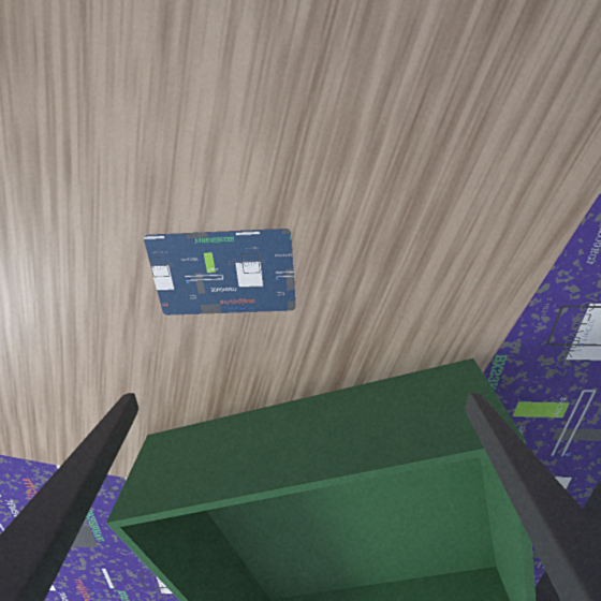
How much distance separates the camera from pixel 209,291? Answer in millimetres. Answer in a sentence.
Its depth is about 235 millimetres.

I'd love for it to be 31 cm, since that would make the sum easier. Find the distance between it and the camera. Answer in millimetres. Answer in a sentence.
The camera is 235 millimetres from pixel 209,291.

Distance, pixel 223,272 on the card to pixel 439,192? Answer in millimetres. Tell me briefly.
Around 131 millimetres, point to point.

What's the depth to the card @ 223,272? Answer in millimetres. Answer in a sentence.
It's 229 millimetres away.

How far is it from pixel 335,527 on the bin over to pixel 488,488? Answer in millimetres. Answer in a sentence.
I get 140 millimetres.

